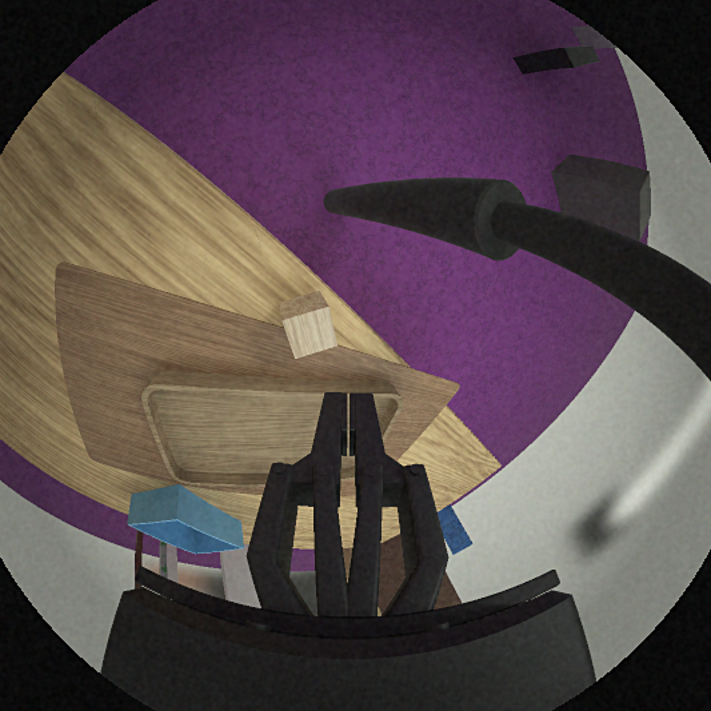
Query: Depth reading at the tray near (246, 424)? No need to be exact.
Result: 27cm
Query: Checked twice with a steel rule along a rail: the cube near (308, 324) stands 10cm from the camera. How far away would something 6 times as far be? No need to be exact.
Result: 60cm
